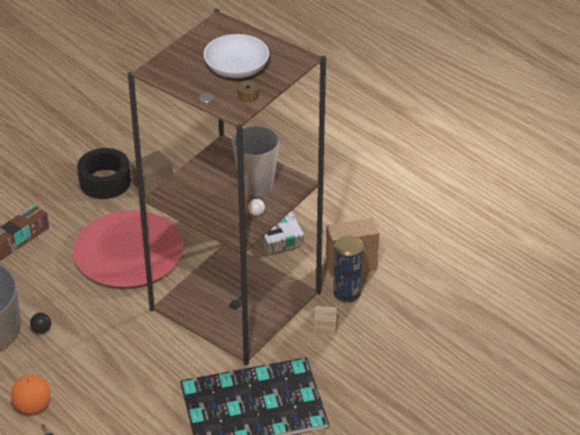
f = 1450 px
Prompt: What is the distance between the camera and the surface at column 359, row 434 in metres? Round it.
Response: Approximately 2.5 meters.

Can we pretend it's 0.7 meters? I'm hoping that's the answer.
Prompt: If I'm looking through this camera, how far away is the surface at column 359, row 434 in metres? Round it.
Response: Around 2.5 meters.

